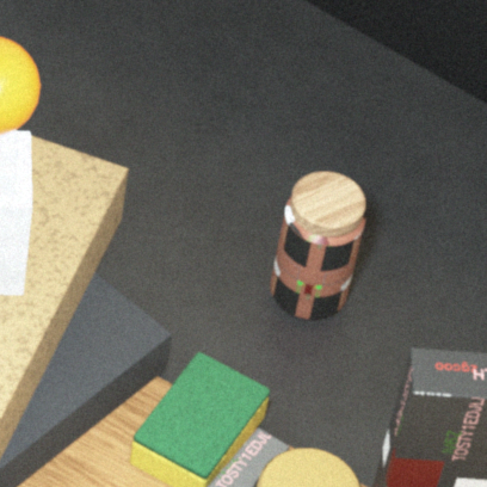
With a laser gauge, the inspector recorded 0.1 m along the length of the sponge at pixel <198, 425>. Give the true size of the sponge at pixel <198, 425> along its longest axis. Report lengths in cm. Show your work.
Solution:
True size ≈ 10.0 cm (as stated)
So the length is 10.0 cm.
